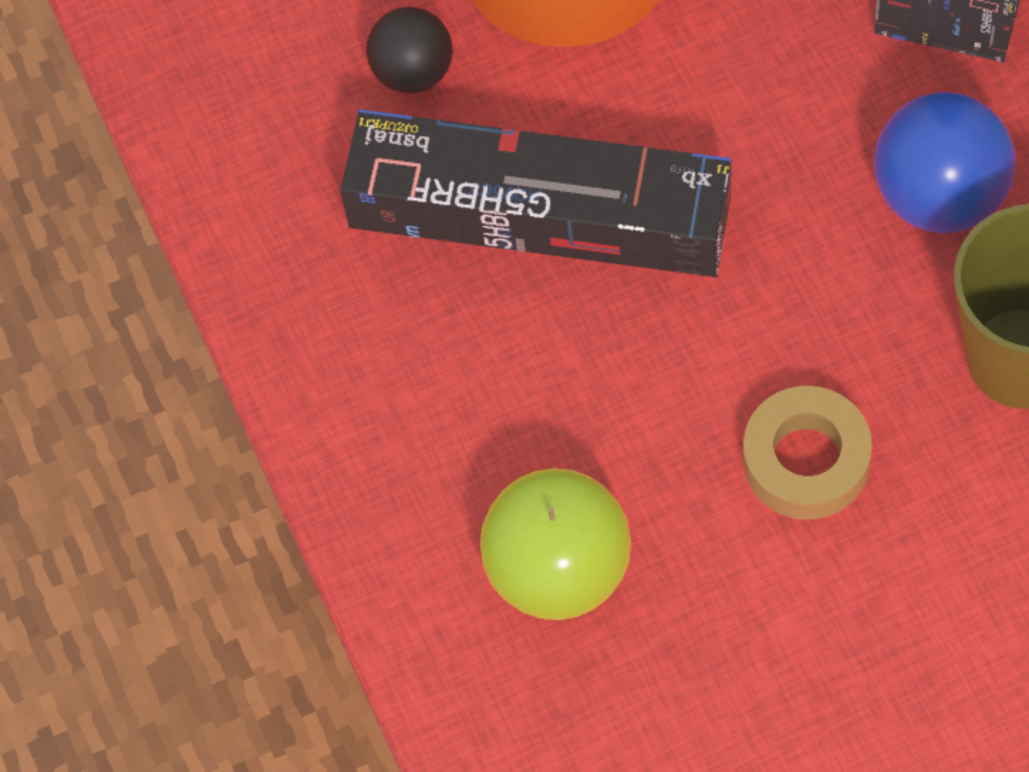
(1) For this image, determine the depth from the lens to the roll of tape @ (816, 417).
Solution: Looks like 1.48 m.
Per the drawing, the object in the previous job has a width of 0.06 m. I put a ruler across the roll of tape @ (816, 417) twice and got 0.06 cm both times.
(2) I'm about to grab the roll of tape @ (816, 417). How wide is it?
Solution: It looks closer to 0.06 m, so I'd double-check that 0.06 cm.
